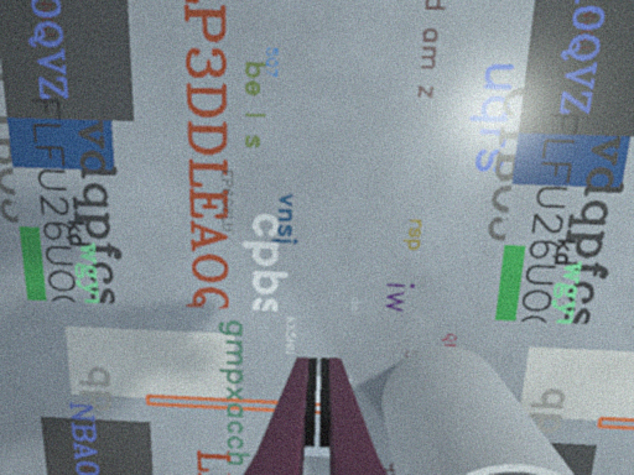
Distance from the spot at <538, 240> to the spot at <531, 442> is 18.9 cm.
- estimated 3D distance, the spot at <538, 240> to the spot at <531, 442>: 18.9 cm
